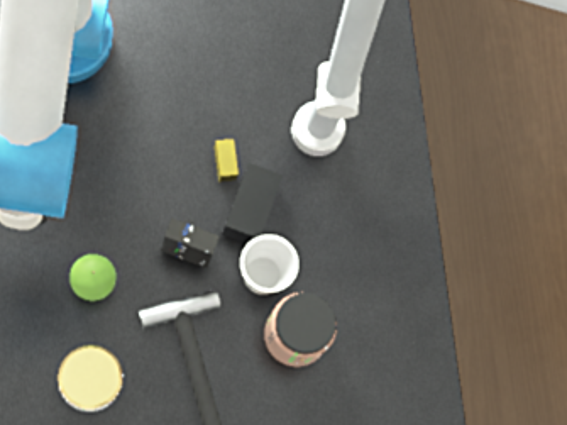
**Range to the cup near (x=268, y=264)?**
217cm

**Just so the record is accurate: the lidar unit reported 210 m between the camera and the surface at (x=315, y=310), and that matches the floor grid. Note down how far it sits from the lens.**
210 m can't be right. It looks like about 207cm.

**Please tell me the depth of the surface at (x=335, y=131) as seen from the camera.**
220cm

